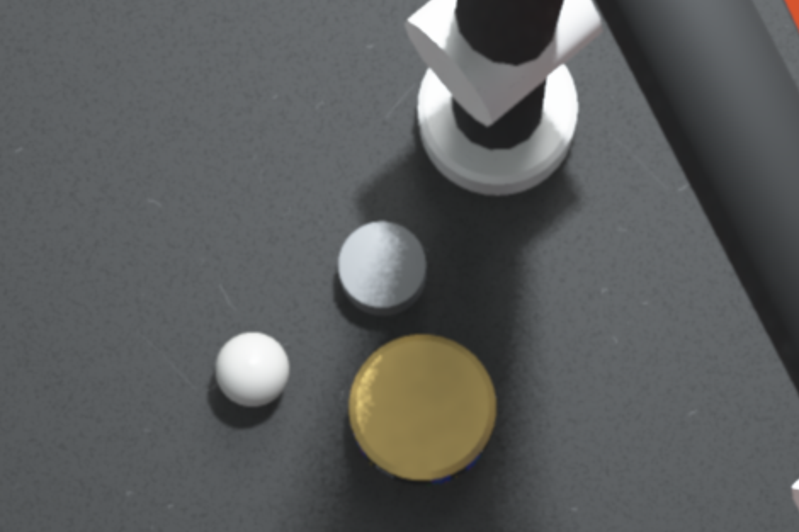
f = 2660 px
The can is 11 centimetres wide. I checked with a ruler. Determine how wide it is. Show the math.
Real size ≈ 11.0 cm (from the question)
Answer: 11.0 cm
